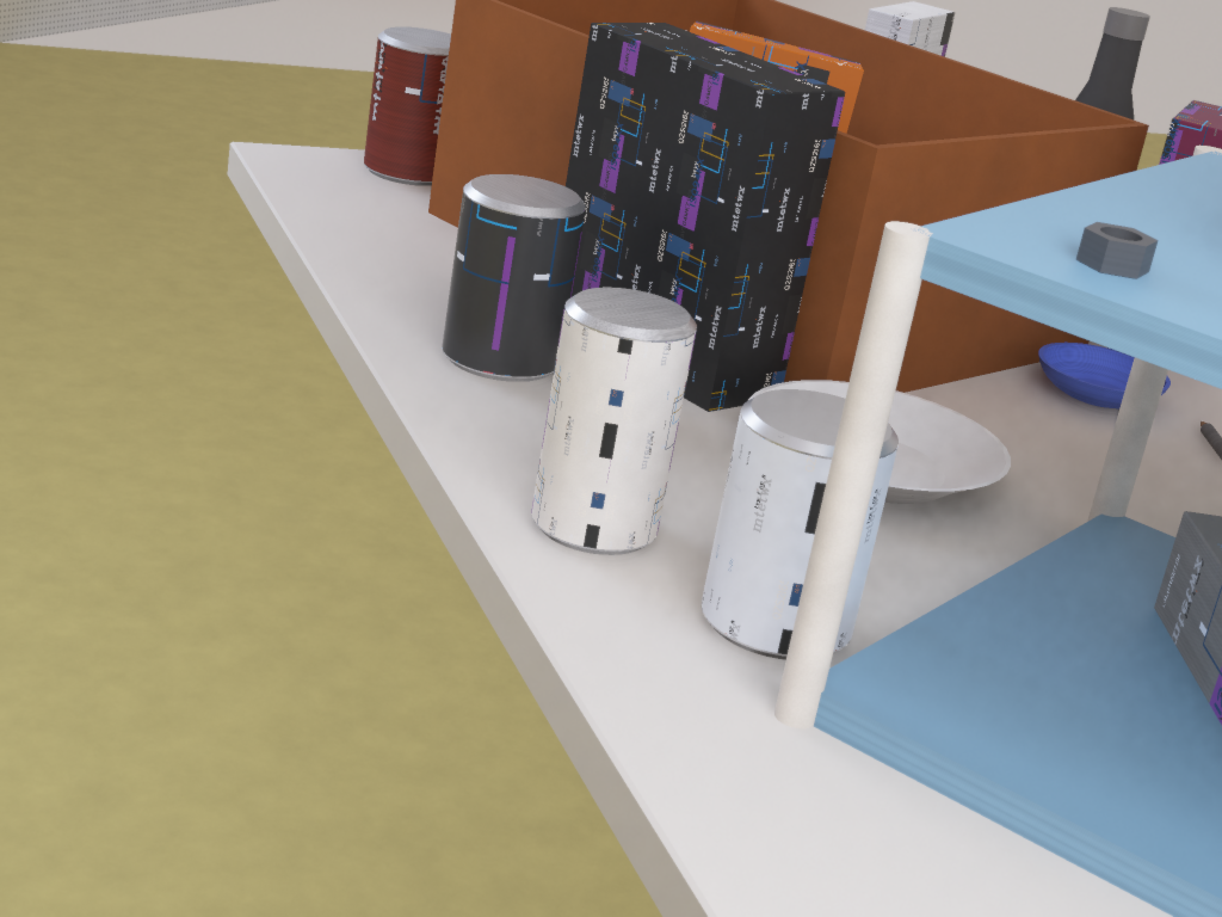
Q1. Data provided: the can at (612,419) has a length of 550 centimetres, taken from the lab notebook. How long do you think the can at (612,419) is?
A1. That 550 centimetres doesn't fit this picture. I'd estimate 13.3 centimetres.

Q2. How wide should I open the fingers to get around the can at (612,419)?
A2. about 6.4 centimetres

